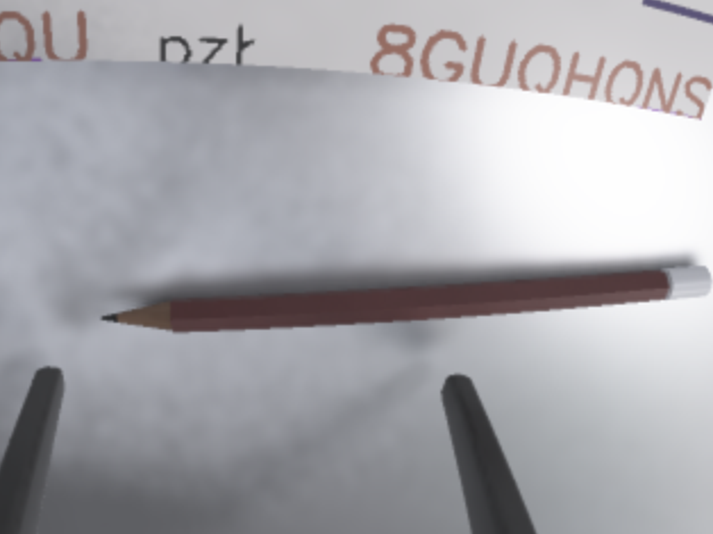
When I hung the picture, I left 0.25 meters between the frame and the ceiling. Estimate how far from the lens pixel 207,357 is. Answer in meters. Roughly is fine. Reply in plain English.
It's 0.15 meters away.

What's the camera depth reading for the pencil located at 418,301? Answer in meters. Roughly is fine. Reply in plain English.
Approximately 0.14 meters.

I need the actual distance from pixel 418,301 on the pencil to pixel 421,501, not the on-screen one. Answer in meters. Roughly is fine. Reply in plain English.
About 0.1 meters apart.

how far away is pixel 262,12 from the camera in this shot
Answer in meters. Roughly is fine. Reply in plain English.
0.08 meters.

